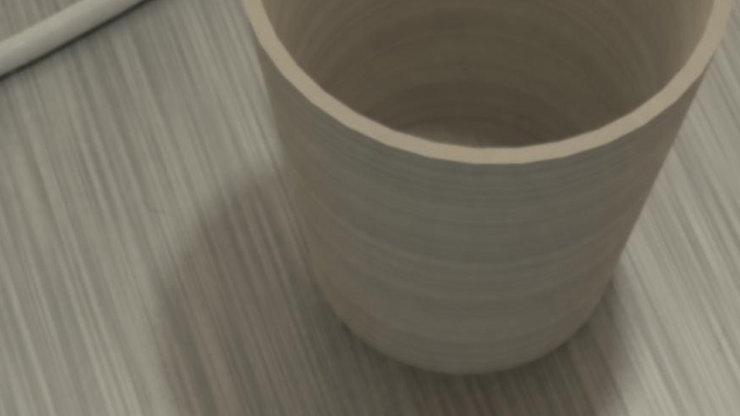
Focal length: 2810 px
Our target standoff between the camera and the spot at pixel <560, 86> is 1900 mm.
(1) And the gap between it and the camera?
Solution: 541 mm
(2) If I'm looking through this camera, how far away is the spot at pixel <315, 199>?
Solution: 494 mm
